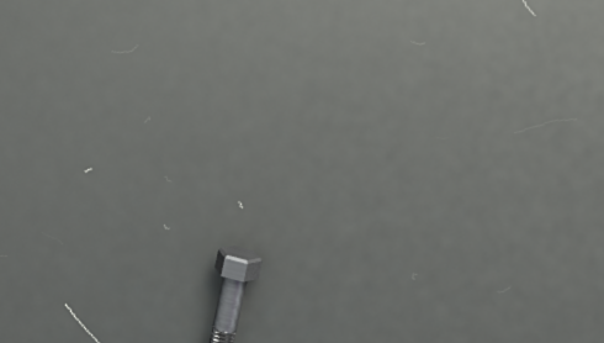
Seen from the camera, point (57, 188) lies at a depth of 0.287 m.
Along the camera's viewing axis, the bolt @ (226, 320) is 0.277 m out.
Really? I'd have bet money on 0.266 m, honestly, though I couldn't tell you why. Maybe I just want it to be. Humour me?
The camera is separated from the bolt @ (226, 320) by 0.277 m.
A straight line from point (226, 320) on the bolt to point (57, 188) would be 0.07 m long.
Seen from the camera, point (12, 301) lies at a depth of 0.297 m.
